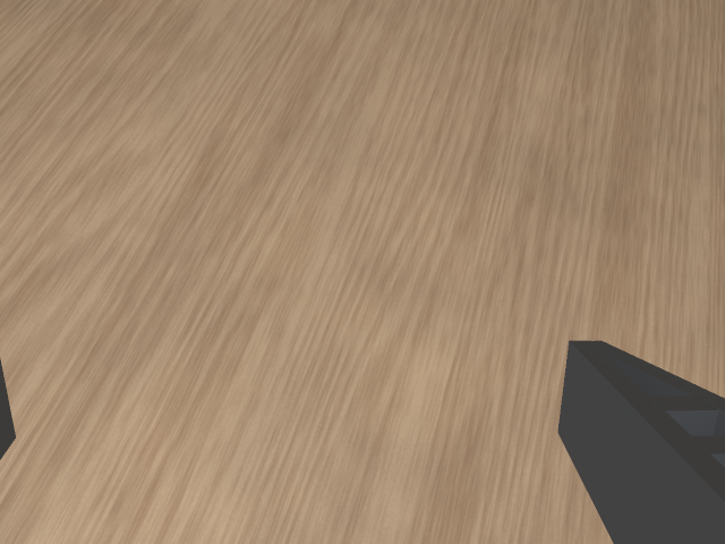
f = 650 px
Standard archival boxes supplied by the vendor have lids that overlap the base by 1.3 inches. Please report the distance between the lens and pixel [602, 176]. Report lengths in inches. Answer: Around 10.1 inches
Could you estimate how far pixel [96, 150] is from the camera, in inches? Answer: Around 9 inches
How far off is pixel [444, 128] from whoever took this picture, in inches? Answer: Around 10.2 inches
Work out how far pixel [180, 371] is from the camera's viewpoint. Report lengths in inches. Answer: Around 7.5 inches
